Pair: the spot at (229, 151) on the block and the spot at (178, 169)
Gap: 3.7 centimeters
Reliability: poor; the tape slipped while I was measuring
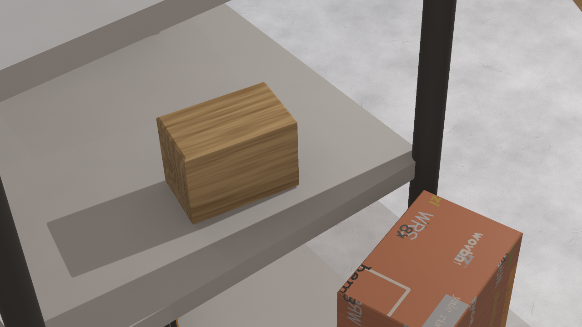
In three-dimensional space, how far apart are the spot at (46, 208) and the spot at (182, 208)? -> 7.8 centimeters
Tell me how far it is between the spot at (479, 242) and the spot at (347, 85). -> 41.7 centimeters
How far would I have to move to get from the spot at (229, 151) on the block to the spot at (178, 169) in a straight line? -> 3 centimeters
